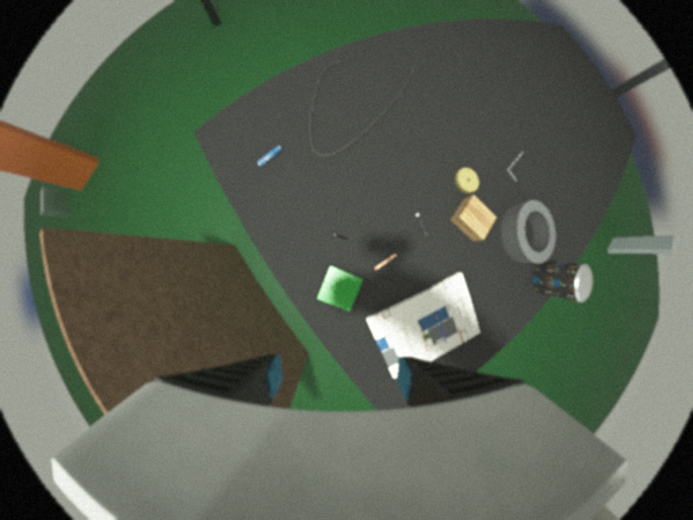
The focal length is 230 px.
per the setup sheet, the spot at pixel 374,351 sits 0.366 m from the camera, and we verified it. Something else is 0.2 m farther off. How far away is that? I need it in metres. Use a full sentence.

It works out to 0.566 m.

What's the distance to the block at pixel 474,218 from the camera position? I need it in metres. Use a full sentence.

The distance between the lens and the block at pixel 474,218 is 0.331 m.

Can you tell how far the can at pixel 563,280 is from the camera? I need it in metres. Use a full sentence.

Measured from the camera, the can at pixel 563,280 is 0.281 m away.

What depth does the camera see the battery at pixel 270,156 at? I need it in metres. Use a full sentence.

The depth at the battery at pixel 270,156 is 0.347 m.

